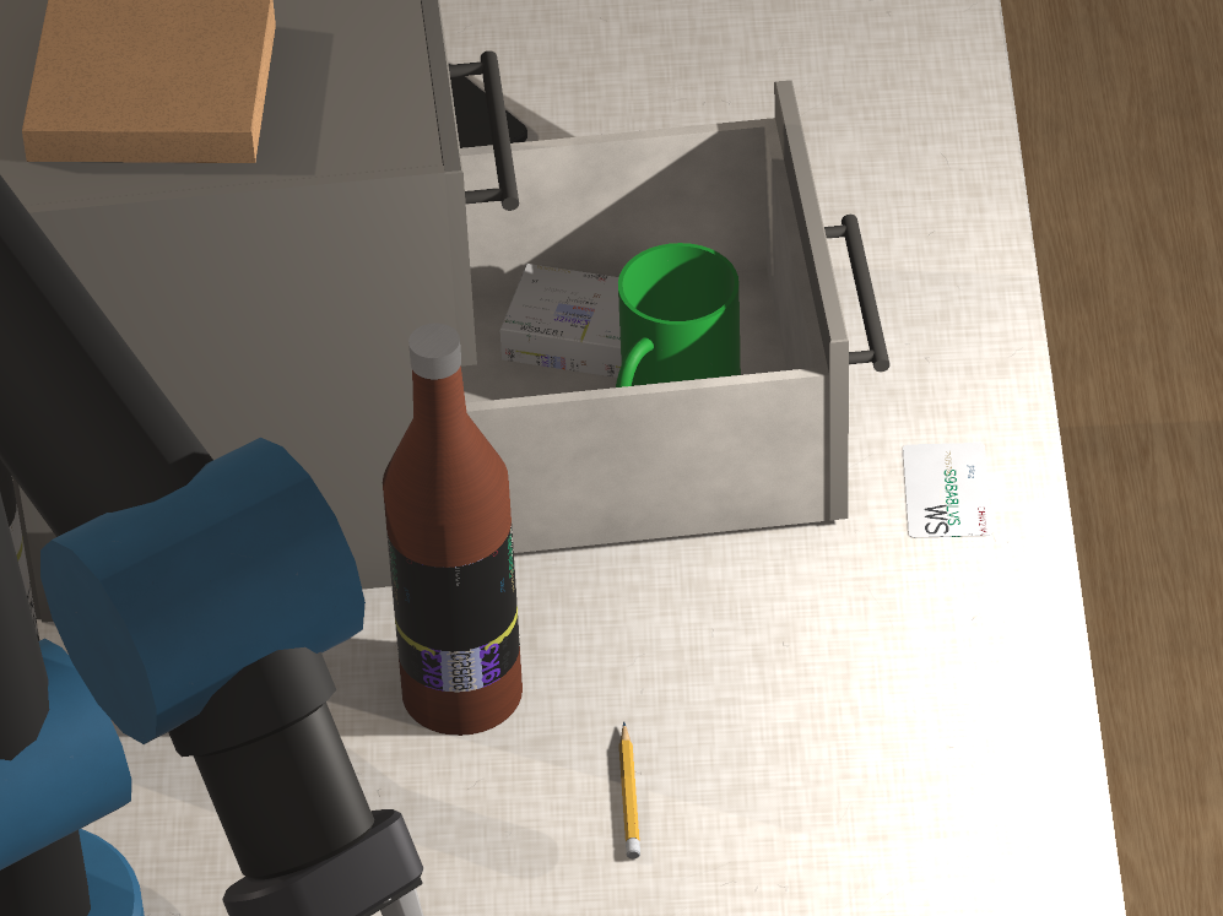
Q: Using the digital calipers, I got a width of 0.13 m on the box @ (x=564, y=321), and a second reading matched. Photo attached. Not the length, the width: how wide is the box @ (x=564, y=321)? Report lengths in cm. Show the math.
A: Physical size ≈ 13.0 cm (from the question)
No estimate is needed, so the answer is 13.0 cm.
